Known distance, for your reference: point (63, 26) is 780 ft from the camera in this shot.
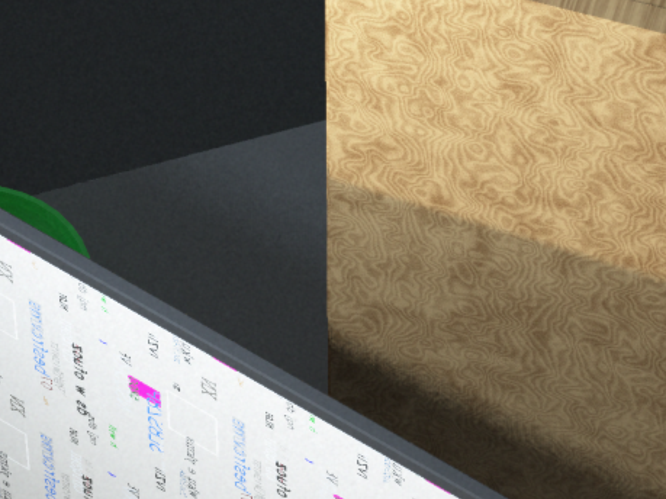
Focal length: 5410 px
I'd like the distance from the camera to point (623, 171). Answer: 7.9 ft
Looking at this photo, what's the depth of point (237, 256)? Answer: 9.7 ft
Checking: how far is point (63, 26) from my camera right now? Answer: 780 ft can't be right. It looks like about 13.3 ft.
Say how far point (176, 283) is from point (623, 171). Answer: 1.9 ft
